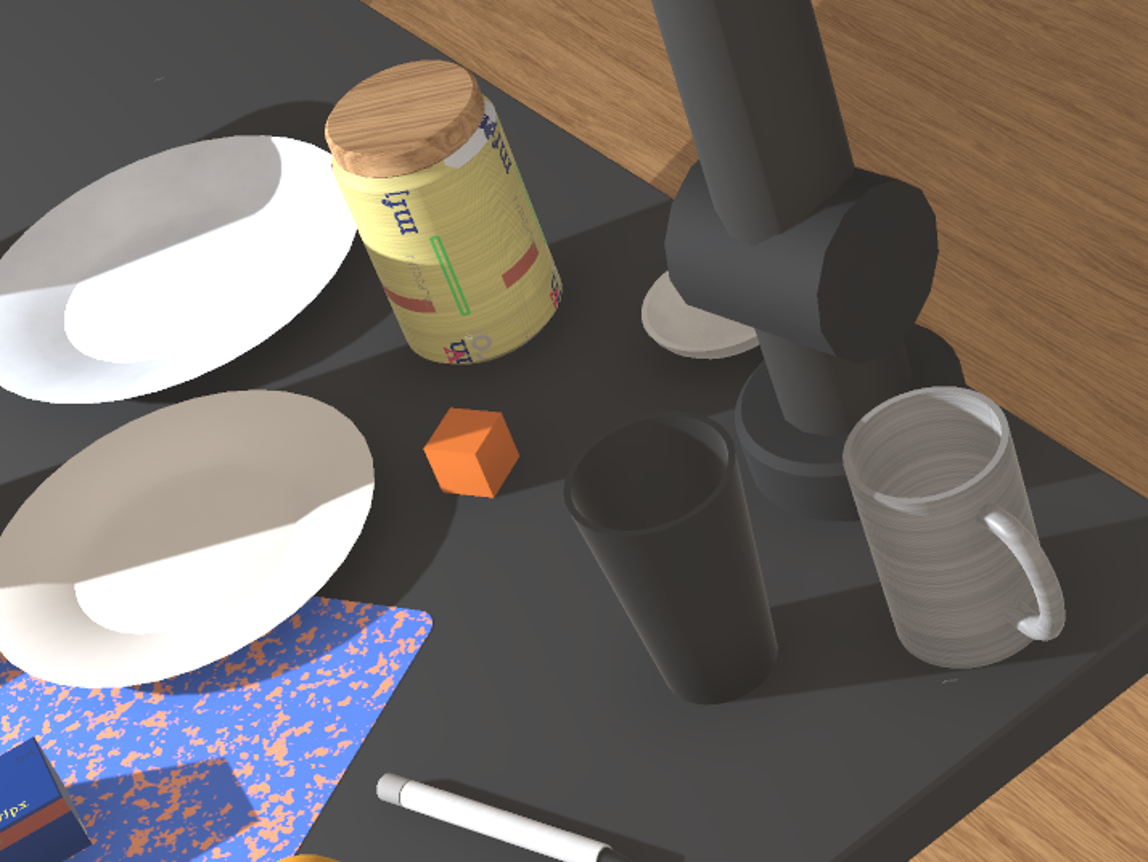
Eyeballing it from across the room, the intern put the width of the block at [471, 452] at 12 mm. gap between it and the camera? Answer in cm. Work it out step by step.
Real size ≈ 4.6 cm
Endpoints: (425, 447), (518, 457)
Size in the image = √((518 − 425)² + (457 − 447)²) = 94 px
Focal length ≈ 2750 px
Distance = focal length × real size ÷ size in the image = 2750 × 4.6 ÷ 94 = 134.6 cm
